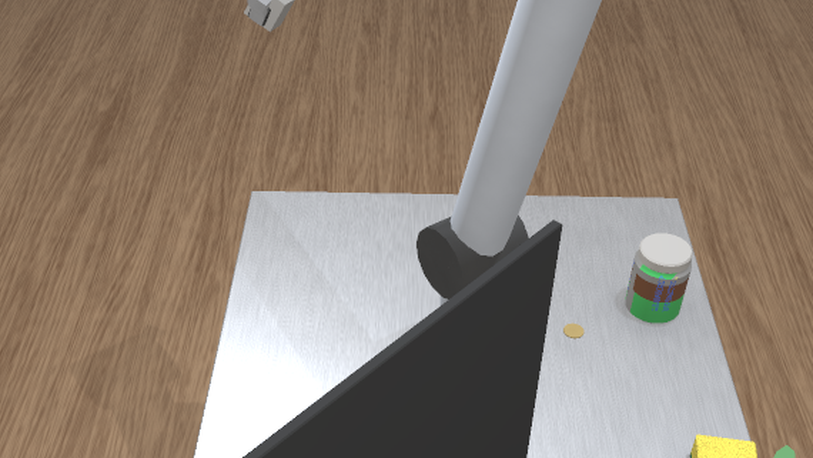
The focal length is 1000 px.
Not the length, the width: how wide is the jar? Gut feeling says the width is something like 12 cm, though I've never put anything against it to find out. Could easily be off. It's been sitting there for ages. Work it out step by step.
Distance from the camera: about 120.1 cm
Endpoints: (632, 271), (686, 285)
Size in the image = sqrt((686 - 632)^2 + (285 - 271)^2) = 56 px
Actual size = distance from the camera * size in the image / focal length = 120.1 * 56 / 1000 = 6.7 cm
